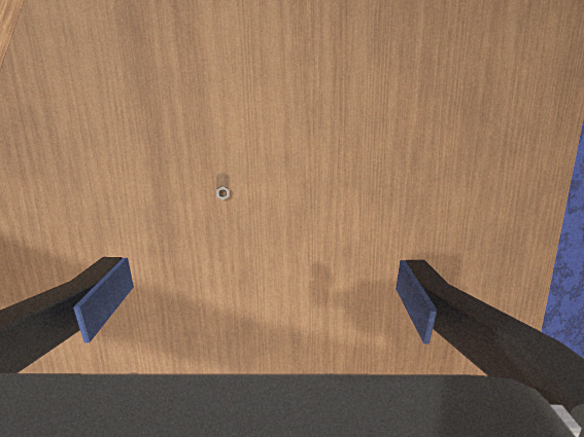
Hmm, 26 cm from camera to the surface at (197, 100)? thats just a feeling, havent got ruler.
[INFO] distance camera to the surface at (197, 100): 33 cm.
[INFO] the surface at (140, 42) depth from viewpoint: 31 cm.
